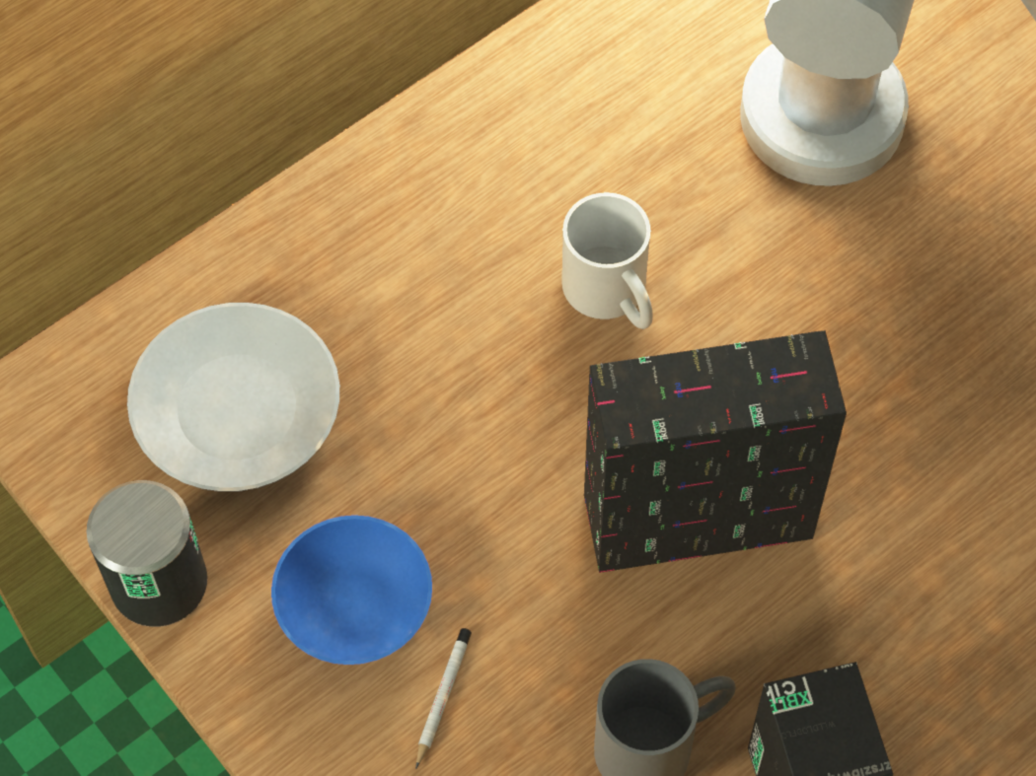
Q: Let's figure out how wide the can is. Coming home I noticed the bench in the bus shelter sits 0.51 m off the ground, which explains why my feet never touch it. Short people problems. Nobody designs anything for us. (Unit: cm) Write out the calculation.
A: Distance from the camera ~ 166.4 cm
Opposite edges: (100, 569), (195, 537)
Apparent span = sqrt((195 - 100)**2 + (569 - 537)**2) = 100 px
Focal length ~ 2330 px
Real span = distance from the camera * apparent span / focal length = 166.4 * 100 / 2330 = 7.1 cm
